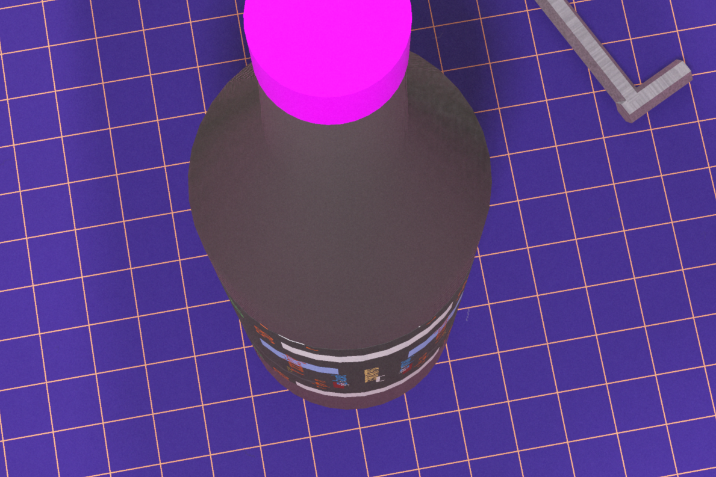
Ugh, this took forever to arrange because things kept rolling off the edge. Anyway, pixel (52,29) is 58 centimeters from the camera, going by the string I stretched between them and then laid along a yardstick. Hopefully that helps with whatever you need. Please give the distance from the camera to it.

From what you told me, 58 centimeters.

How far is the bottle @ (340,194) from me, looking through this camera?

The camera is 33 centimeters from the bottle @ (340,194).

